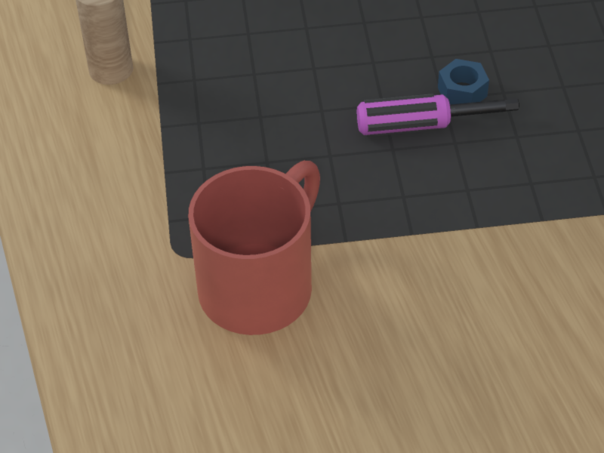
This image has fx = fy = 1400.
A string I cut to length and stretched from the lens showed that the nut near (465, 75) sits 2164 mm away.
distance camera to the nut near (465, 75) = 2164 mm
